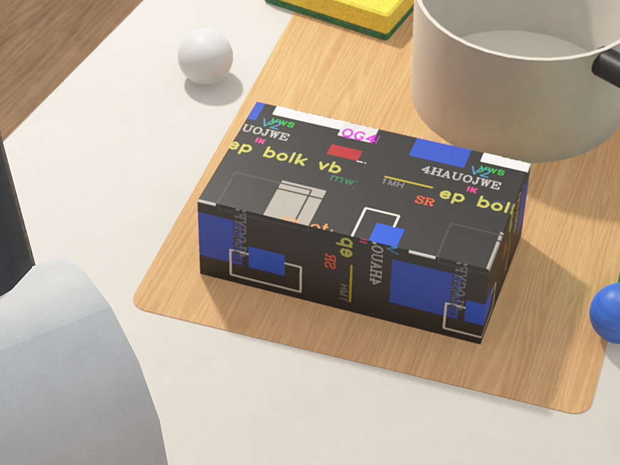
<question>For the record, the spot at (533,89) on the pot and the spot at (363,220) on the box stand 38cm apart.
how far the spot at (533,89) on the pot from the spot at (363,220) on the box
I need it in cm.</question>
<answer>38</answer>
